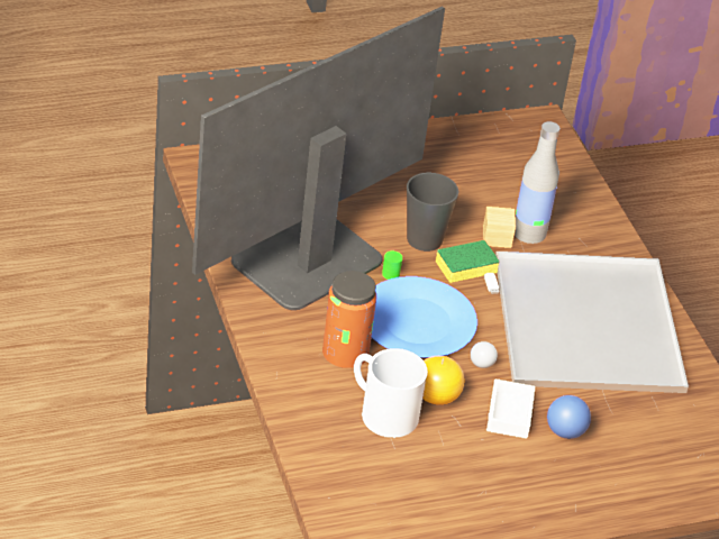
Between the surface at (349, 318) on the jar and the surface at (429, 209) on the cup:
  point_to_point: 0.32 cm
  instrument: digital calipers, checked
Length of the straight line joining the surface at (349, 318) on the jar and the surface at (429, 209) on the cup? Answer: That 0.32 cm doesn't fit this picture. I'd estimate 0.32 m.
